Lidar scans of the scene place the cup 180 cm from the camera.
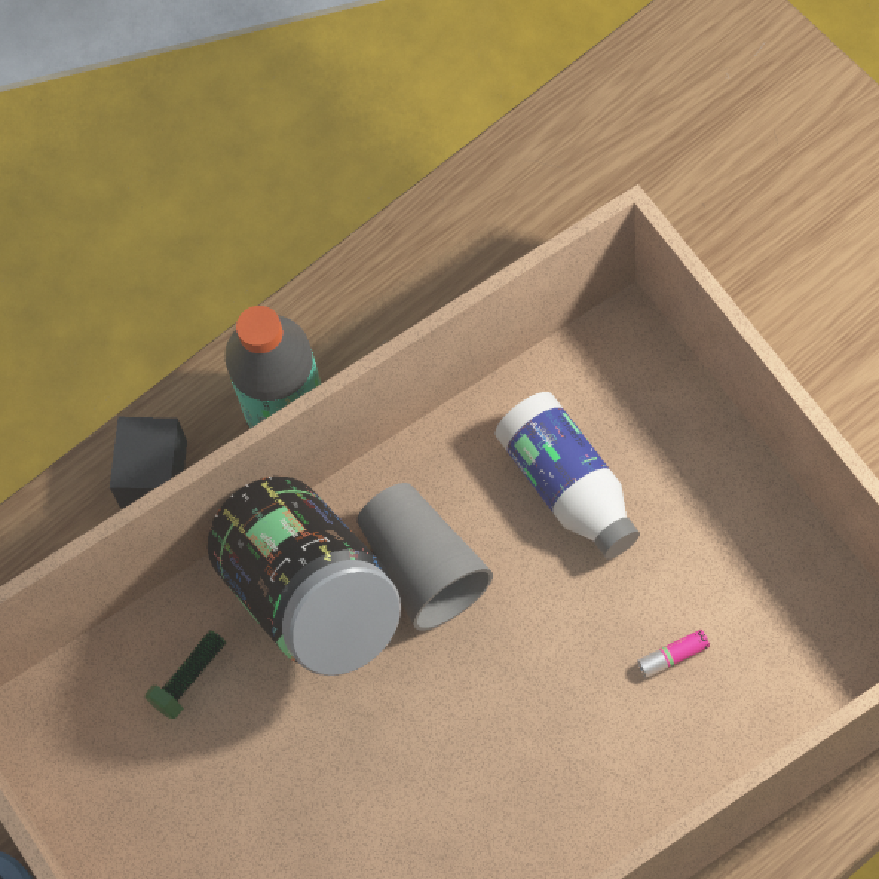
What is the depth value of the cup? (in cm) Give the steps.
Distance = 180.0 cm, as given
No estimate is needed, so the answer is 180.0 cm.
